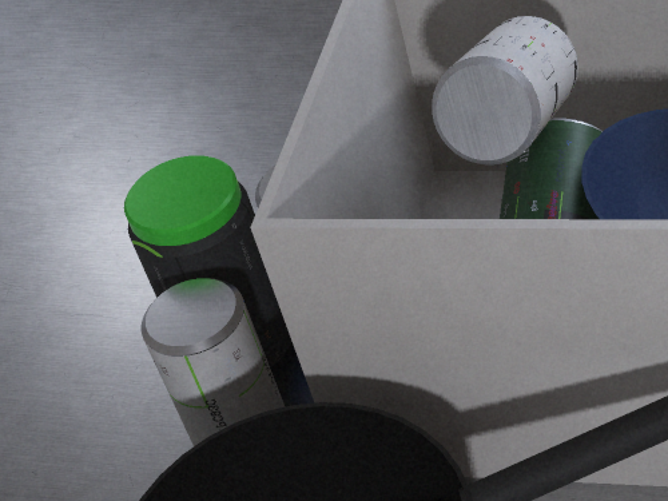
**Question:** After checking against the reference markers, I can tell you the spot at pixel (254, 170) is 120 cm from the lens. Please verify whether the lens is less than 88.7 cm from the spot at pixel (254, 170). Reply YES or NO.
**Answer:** NO.

